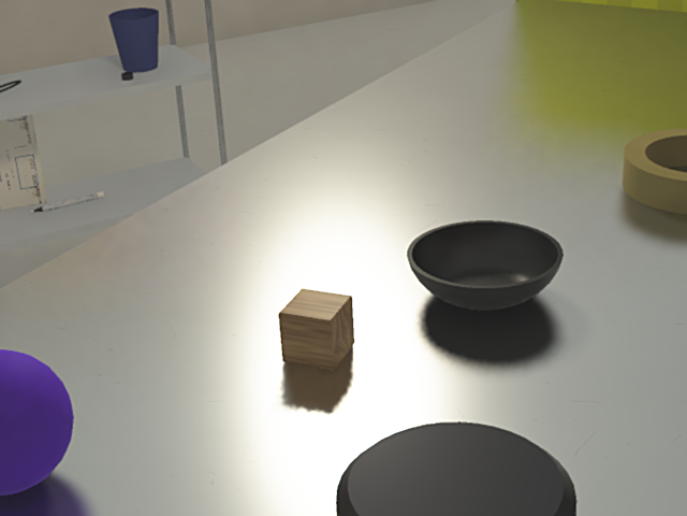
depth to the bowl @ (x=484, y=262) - 731 millimetres
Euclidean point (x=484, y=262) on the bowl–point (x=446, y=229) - 32 millimetres
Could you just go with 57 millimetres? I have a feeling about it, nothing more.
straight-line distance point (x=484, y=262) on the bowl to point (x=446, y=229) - 32 millimetres
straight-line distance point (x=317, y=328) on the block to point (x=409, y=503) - 278 millimetres
